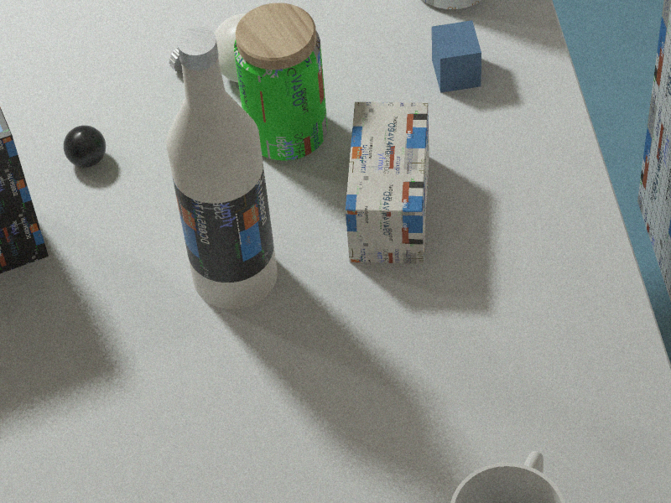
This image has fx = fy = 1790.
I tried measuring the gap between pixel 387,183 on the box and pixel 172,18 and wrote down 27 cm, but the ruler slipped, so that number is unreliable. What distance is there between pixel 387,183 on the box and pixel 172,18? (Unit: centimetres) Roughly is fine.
37 cm
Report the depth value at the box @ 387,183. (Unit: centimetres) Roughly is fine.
156 cm
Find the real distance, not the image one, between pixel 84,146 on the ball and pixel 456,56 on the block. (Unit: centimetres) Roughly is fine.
36 cm
